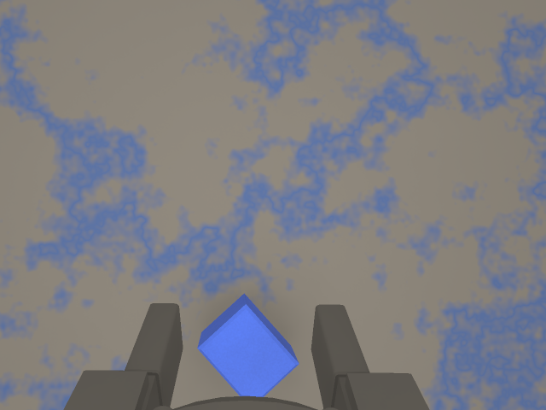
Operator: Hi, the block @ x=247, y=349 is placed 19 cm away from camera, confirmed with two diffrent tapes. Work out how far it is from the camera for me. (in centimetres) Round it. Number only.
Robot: 19
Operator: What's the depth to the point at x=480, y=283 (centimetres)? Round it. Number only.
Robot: 24
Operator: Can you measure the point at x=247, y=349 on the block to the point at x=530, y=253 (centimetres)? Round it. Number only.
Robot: 20
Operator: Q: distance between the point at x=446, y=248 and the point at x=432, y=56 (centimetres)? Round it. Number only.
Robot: 13
